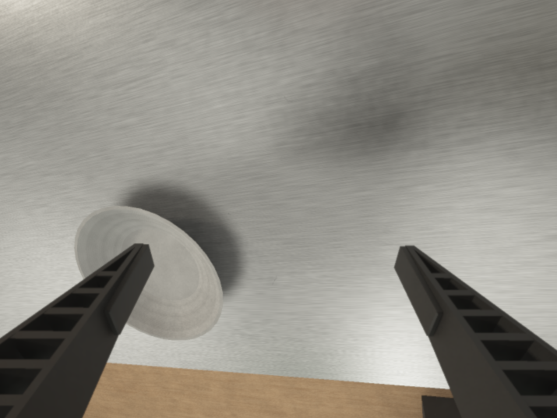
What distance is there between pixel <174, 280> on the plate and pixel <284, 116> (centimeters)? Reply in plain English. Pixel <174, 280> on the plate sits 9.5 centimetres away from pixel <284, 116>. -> According to the information above, 9.5 centimetres.
